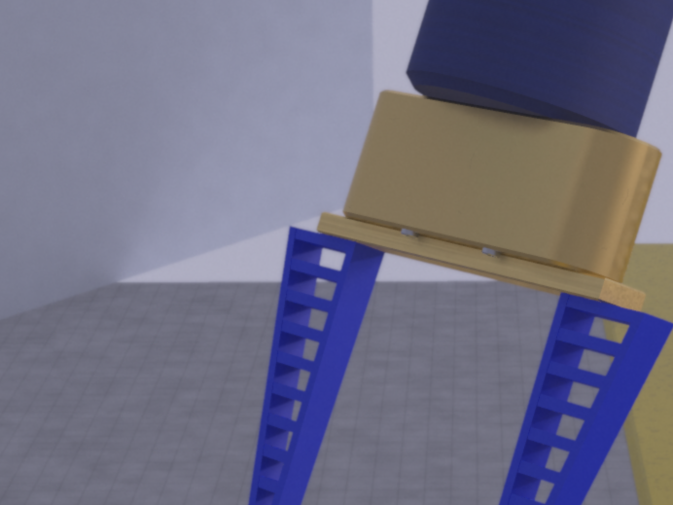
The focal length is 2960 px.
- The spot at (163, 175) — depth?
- About 570.8 cm
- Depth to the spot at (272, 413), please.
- About 82.6 cm
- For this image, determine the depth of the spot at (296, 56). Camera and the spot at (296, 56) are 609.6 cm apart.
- 609.6 cm
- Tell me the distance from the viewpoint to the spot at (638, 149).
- About 74.3 cm
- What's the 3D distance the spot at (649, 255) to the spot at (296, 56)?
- About 377 cm
